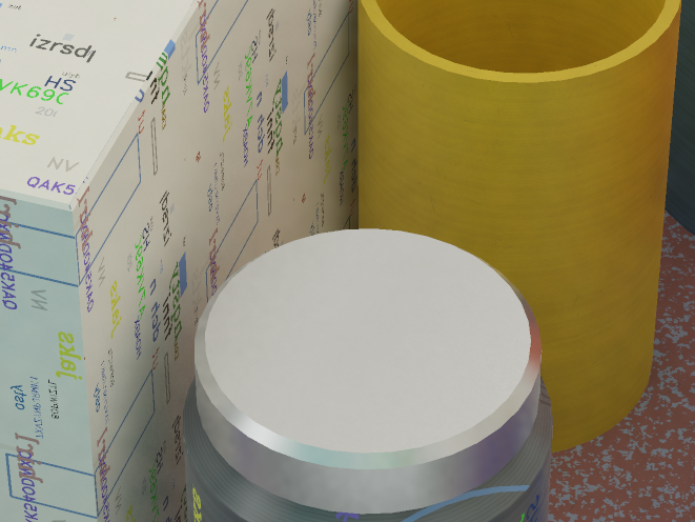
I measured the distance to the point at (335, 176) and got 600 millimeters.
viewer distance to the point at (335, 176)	600 millimeters
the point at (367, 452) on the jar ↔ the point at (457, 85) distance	103 millimeters
